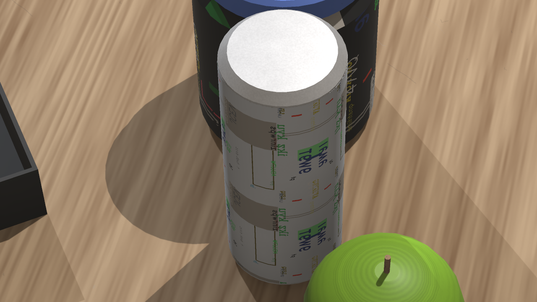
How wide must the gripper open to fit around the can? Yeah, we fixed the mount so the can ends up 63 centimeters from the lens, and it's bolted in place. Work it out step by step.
Depth ≈ 63.0 cm (your figure)
Edges: (222, 147), (344, 147)
Apparent span = 344 - 222 = 122 px
Focal length ≈ 1600 px
True span = depth * apparent span / focal length = 63.0 * 122 / 1600 = 4.8 cm
